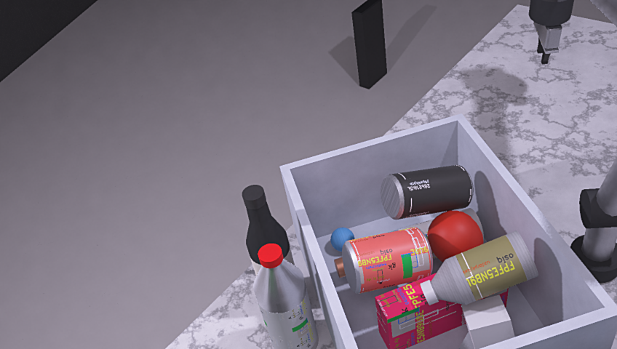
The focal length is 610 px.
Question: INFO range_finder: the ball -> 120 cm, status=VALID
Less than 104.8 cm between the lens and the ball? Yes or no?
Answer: No

